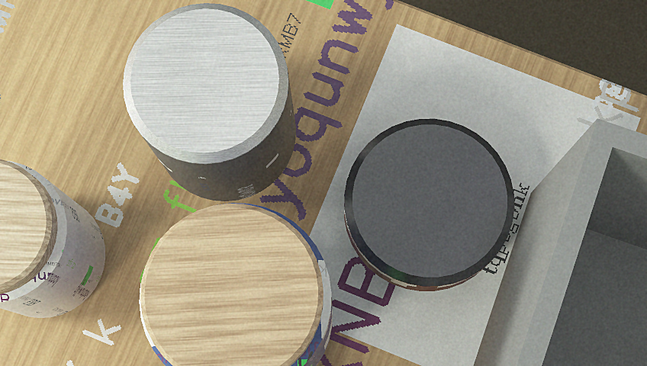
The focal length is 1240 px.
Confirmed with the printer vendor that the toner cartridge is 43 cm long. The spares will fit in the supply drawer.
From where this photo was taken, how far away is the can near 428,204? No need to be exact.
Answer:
Estimated at 62 cm.
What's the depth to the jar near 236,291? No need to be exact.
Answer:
50 cm, roughly.
